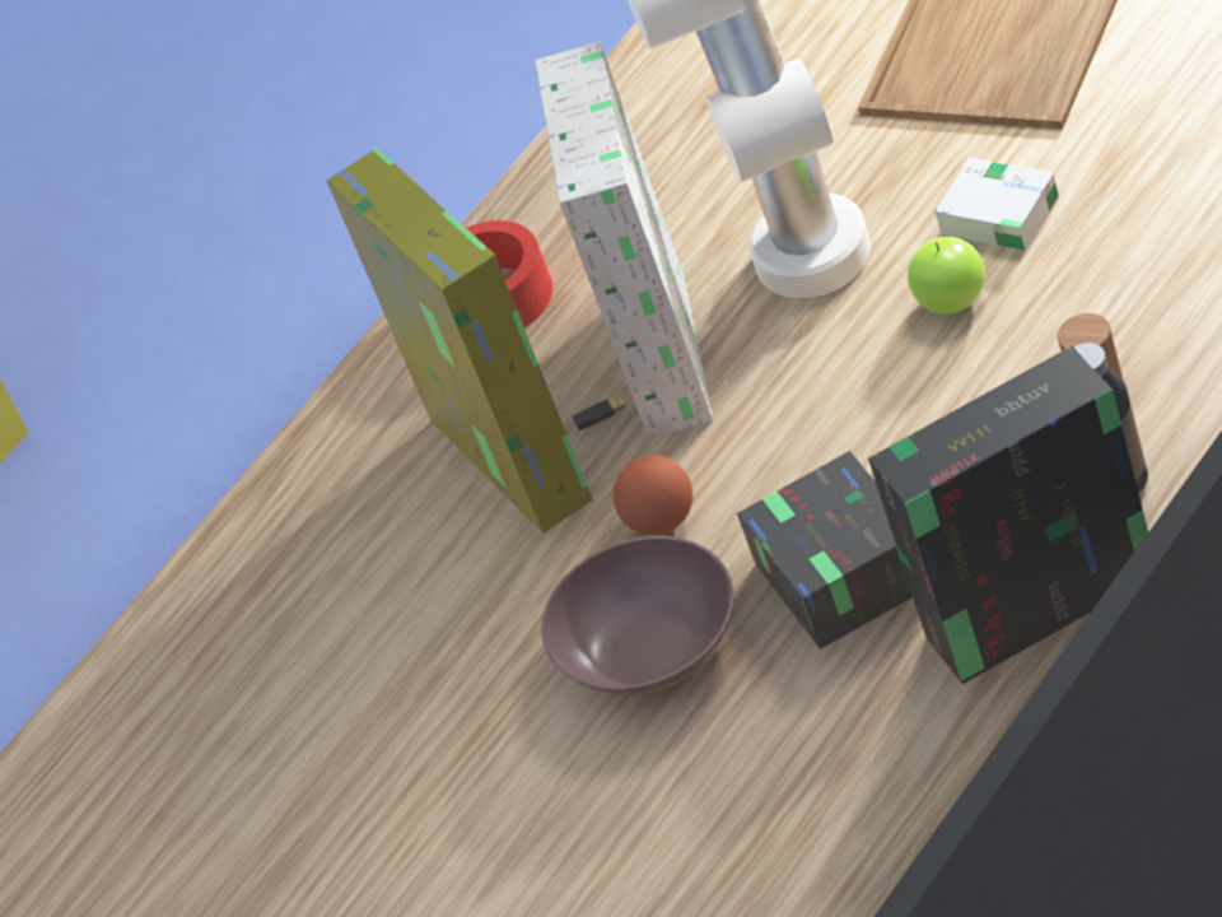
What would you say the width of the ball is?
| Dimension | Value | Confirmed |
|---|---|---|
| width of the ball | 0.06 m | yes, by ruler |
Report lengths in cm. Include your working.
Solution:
True size: about 6.0 cm (as stated)
So the width is 6.0 cm.
